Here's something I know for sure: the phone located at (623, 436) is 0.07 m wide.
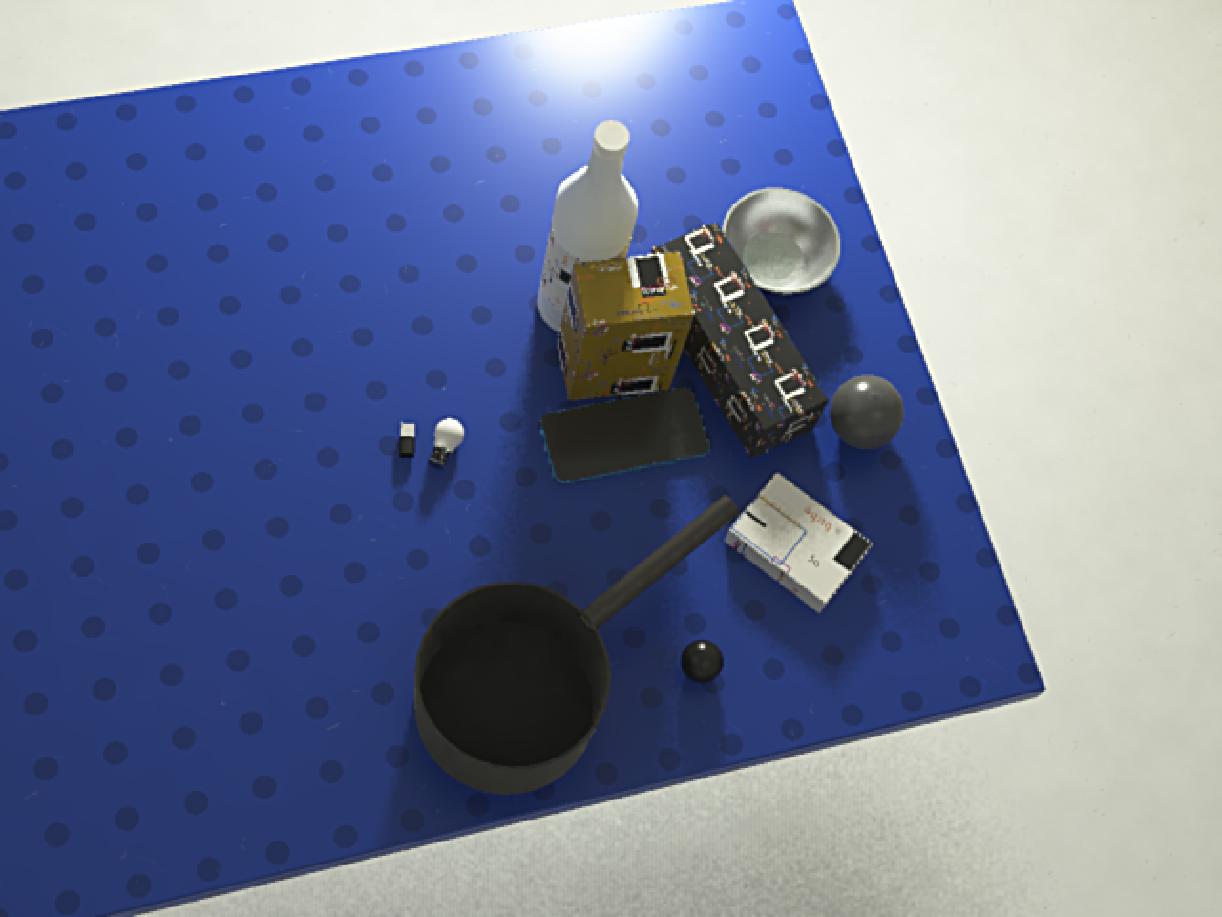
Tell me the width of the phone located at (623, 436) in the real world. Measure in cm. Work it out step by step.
Real size ~ 7.0 cm, as given
No estimate is needed, so the answer is 7.0 cm.
